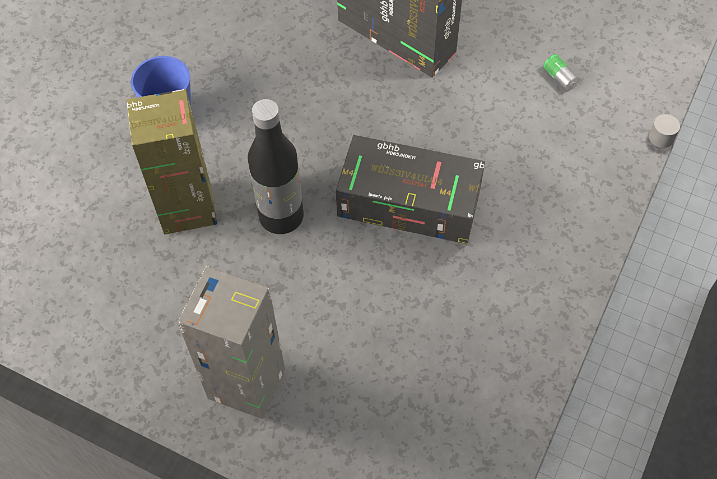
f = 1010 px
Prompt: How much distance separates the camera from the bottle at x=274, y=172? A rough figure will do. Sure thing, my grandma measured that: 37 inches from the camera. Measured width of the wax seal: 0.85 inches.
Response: 37 inches

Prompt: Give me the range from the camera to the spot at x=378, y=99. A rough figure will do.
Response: 44 inches

